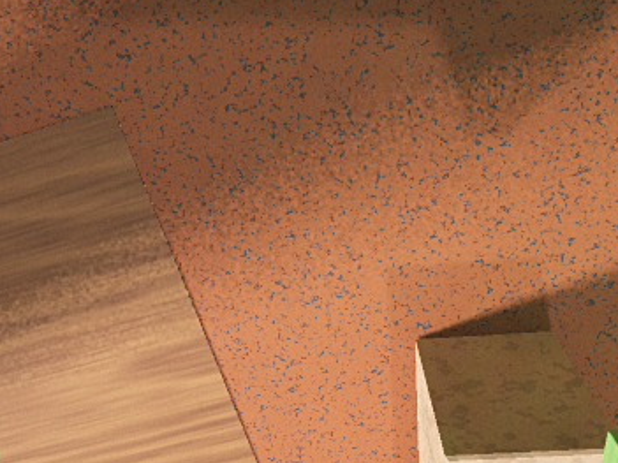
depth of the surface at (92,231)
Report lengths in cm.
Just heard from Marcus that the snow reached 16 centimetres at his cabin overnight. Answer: 19.3
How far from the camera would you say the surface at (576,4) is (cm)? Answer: 17.2
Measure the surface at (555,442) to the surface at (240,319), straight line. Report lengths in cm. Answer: 8.9
